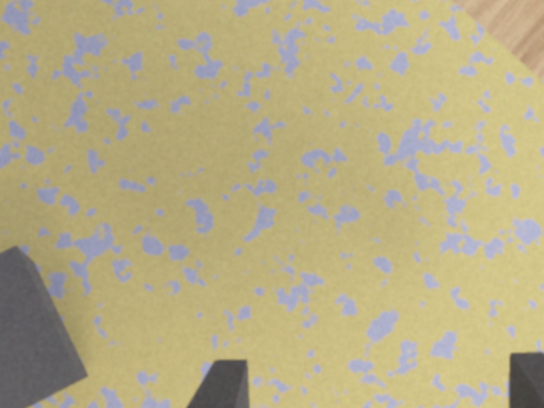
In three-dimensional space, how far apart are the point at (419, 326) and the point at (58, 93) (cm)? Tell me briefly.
Looks like 11.5cm.
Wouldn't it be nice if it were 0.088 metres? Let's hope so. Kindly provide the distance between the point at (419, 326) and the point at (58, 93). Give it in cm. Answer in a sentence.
The distance is about 11.5cm.
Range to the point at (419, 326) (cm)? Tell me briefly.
Roughly 23.2cm from the viewpoint.
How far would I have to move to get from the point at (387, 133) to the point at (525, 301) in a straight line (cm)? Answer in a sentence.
I'd say 6.1cm.
